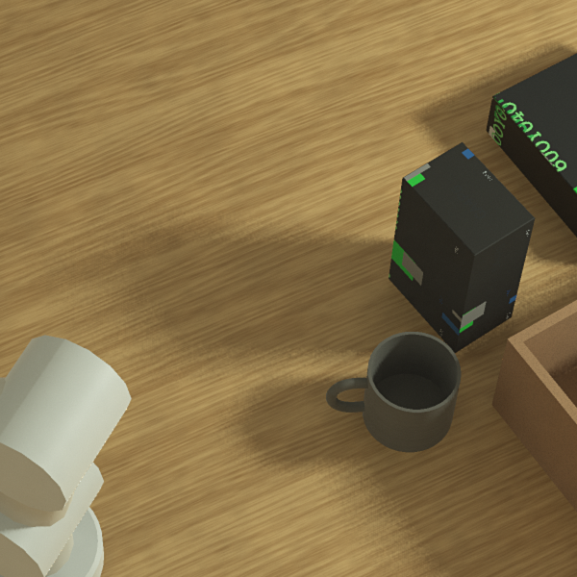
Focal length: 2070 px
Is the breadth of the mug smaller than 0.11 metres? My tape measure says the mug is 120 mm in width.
No.
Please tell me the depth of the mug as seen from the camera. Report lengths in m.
2.44 metres.
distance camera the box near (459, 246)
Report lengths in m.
2.32 metres.
